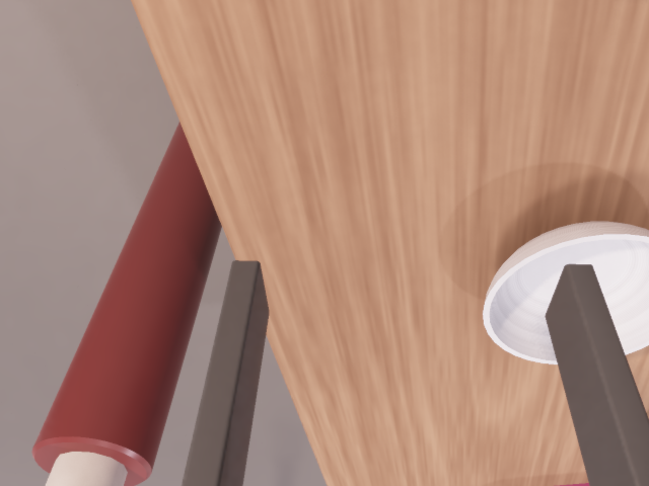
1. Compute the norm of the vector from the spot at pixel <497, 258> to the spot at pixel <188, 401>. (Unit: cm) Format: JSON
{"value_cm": 180.6}
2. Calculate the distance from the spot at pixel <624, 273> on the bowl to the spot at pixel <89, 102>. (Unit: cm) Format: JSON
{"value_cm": 107.3}
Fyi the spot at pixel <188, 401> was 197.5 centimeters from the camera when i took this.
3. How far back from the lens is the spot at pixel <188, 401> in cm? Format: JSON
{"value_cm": 197.5}
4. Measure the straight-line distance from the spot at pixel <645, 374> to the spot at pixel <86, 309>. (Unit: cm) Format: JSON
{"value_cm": 155.1}
